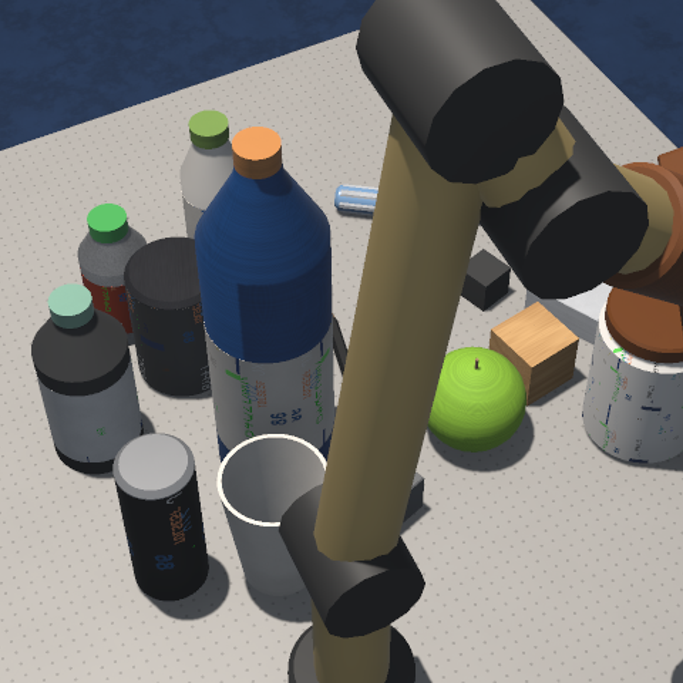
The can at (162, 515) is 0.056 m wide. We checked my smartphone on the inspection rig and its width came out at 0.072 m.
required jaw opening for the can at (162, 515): 0.056 m.
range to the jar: 1.183 m.
